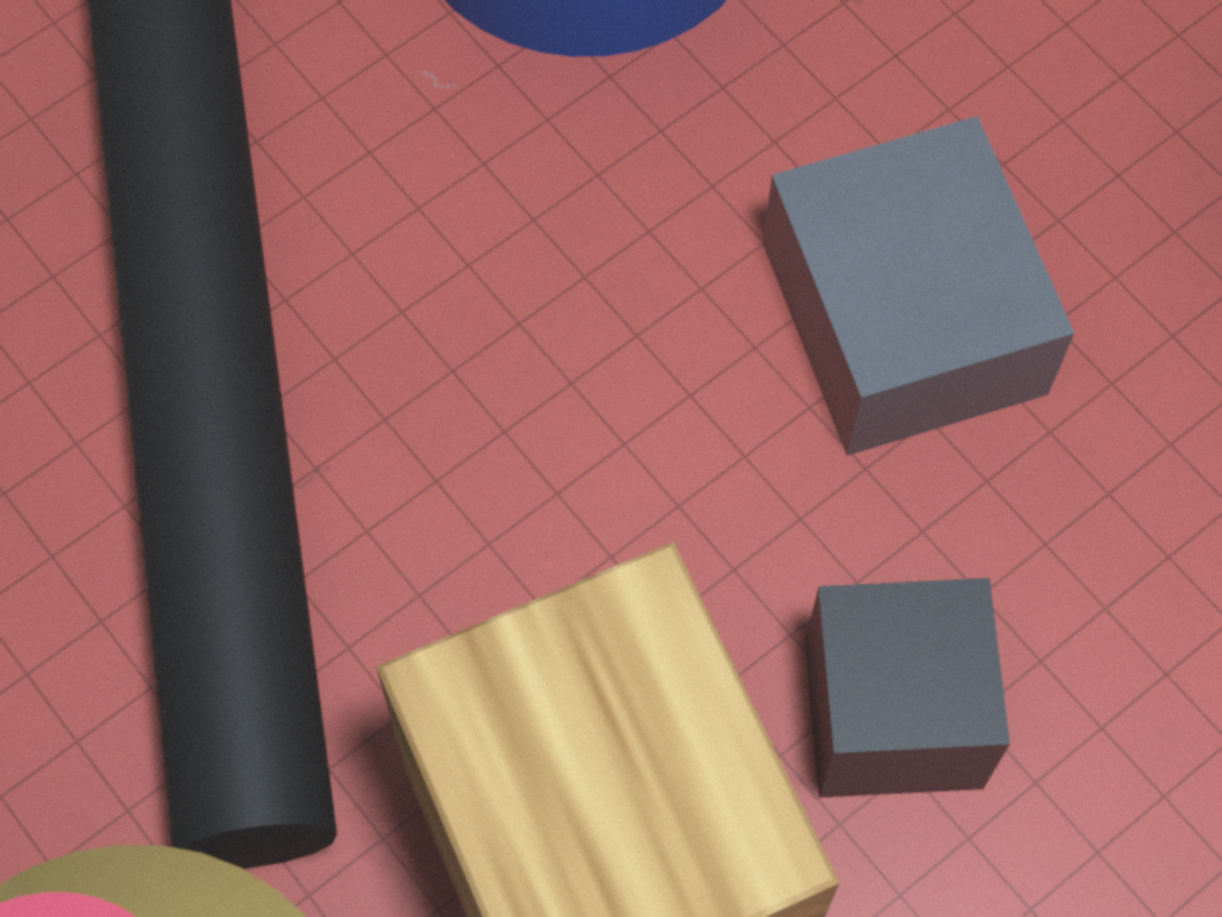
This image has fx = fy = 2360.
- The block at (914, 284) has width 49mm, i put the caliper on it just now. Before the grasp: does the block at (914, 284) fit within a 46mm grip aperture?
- No
